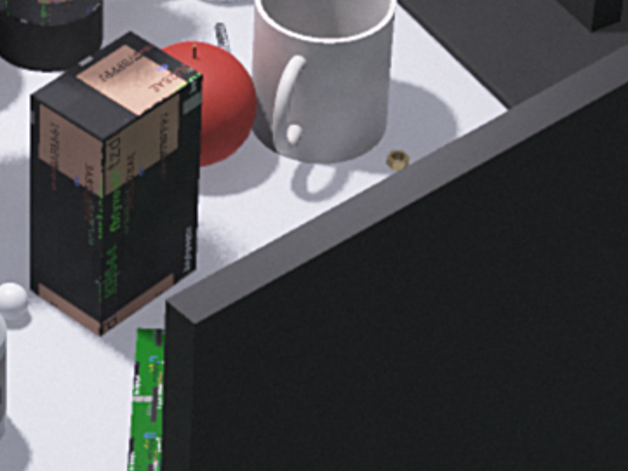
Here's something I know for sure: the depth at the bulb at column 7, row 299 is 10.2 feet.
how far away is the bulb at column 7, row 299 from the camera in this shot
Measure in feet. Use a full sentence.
Seen from the camera, the bulb at column 7, row 299 lies at a depth of 10.2 feet.
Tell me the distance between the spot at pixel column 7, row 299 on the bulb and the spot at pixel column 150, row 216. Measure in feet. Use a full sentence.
From the spot at pixel column 7, row 299 on the bulb to the spot at pixel column 150, row 216 it is 0.4 feet.
